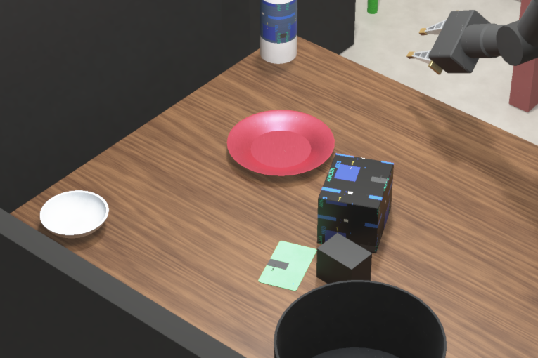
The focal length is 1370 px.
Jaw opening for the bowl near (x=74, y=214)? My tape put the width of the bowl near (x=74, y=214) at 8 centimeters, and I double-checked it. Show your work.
Real size = 8.0 cm (as stated)
No estimate is needed, so the answer is 8.0 cm.
